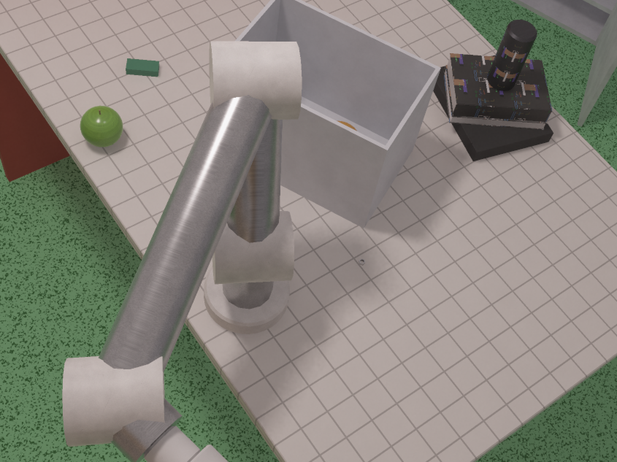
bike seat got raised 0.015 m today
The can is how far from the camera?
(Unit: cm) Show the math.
Real size ≈ 5.2 cm
Opposite edges: (498, 49), (525, 61)
Size in the image = √((525 - 498)² + (61 - 49)²) = 30 px
Focal length ≈ 890 px
Depth = focal length · real size / size in the image = 890 · 5.2 / 30 = 154.3 cm
